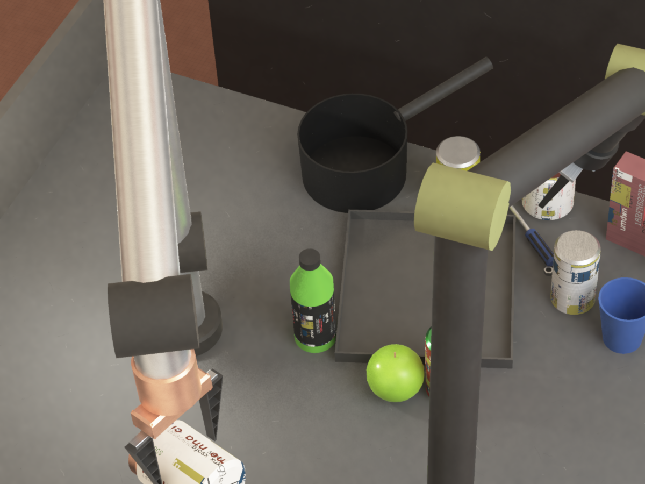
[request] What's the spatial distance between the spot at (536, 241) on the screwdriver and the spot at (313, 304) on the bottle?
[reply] 1.3 ft
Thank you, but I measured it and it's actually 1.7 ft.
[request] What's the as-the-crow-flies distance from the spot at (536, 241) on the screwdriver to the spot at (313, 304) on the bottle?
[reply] 1.7 ft
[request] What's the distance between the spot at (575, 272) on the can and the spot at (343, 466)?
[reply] 1.9 ft
